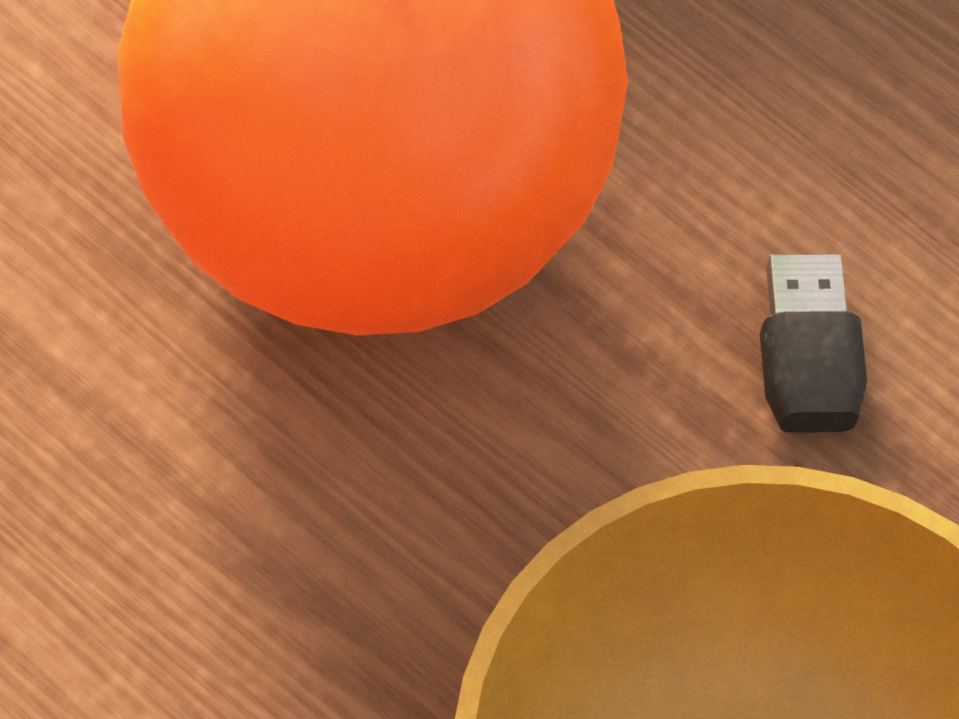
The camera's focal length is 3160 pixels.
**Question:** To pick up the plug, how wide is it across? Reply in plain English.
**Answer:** Measured across, the plug comes to 16 mm.

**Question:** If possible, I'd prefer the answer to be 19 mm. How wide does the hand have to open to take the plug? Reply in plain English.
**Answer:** The width of the plug is 16 mm.

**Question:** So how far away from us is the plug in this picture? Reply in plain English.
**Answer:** The plug sits 514 mm from the camera.

